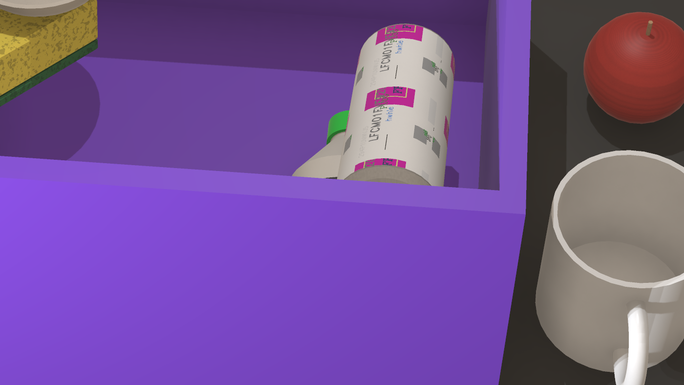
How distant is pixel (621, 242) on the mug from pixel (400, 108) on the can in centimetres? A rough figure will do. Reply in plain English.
That's roughly 17 cm.
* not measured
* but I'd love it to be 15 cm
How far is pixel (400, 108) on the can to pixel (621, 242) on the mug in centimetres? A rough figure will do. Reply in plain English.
Close to 17 cm.
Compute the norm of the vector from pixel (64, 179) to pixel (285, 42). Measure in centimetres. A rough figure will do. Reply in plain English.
approx 35 cm
